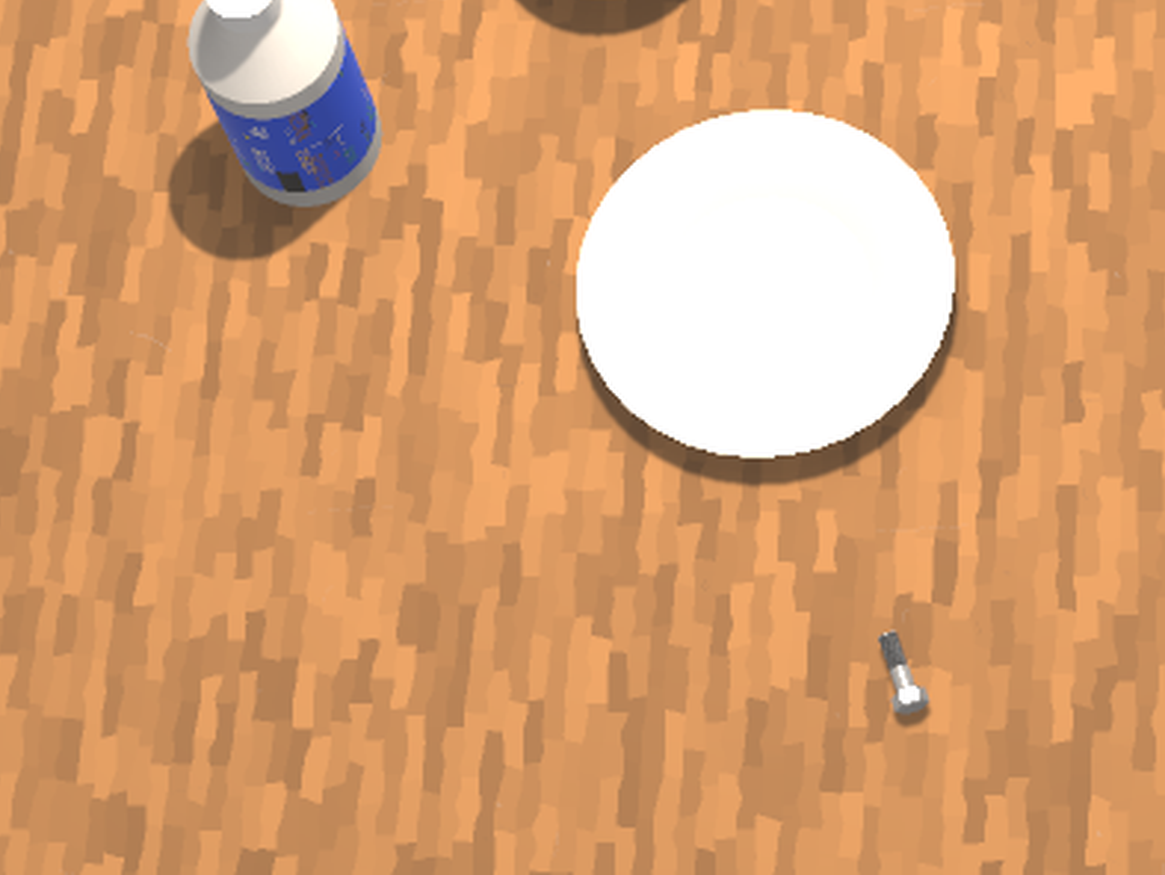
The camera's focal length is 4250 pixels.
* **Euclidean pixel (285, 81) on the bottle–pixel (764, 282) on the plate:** 0.7 feet
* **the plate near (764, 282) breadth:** 0.5 feet
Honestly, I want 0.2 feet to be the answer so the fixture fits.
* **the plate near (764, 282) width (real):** 0.5 feet
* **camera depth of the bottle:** 5.7 feet
